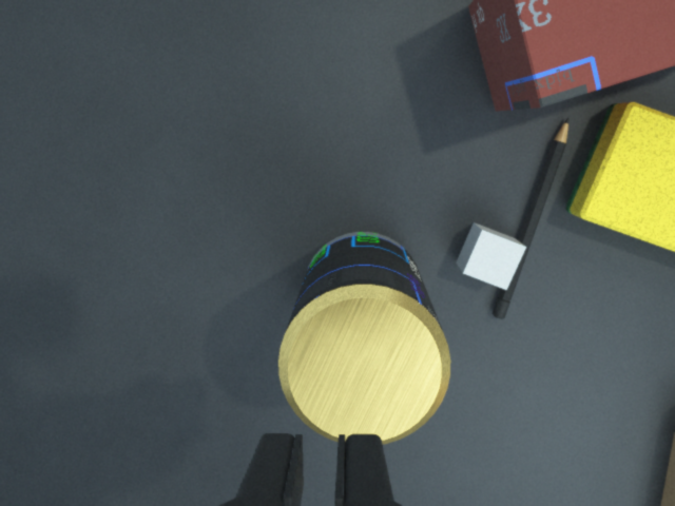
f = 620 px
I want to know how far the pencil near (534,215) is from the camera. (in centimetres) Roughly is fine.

33 centimetres

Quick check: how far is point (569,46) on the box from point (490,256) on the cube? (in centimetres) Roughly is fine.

12 centimetres

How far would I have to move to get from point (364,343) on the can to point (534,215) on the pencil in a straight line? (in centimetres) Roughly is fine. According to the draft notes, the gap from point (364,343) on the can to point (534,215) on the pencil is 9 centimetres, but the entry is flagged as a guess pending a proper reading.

15 centimetres

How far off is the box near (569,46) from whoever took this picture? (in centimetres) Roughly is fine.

24 centimetres

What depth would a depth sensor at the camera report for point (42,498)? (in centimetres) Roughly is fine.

39 centimetres

